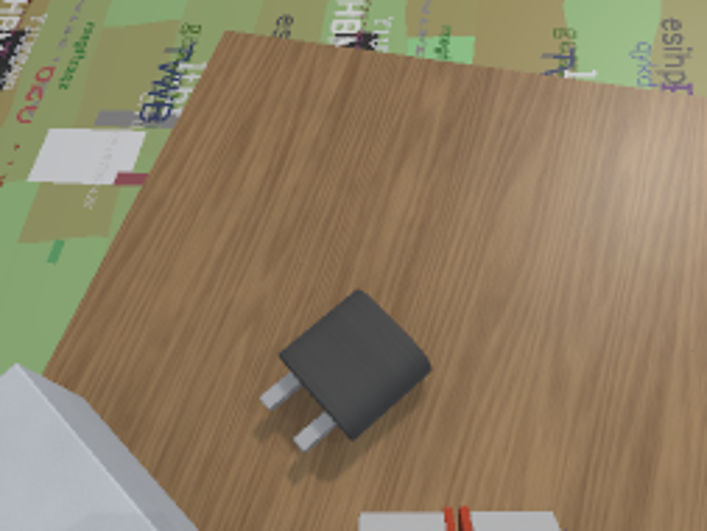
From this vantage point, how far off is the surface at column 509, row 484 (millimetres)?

Approximately 230 millimetres

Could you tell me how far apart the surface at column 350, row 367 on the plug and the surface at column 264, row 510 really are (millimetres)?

Approximately 64 millimetres

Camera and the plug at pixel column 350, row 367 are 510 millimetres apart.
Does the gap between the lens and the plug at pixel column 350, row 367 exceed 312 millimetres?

Yes

